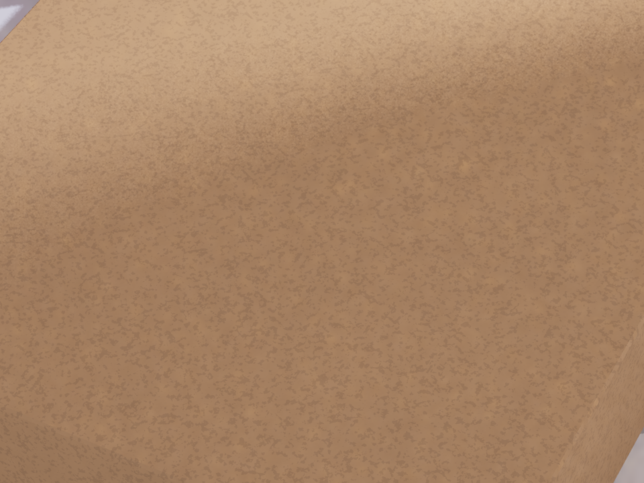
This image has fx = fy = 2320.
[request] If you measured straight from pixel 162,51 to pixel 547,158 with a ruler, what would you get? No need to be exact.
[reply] The distance from pixel 162,51 to pixel 547,158 is 5 inches.
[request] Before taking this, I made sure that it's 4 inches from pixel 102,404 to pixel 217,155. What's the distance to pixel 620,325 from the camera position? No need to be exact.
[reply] The range from the camera to pixel 620,325 is 26 inches.
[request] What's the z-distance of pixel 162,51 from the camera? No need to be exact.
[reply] Measured from the camera, pixel 162,51 is 29 inches away.
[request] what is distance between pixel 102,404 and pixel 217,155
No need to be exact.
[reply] The distance from pixel 102,404 to pixel 217,155 is 4 inches.
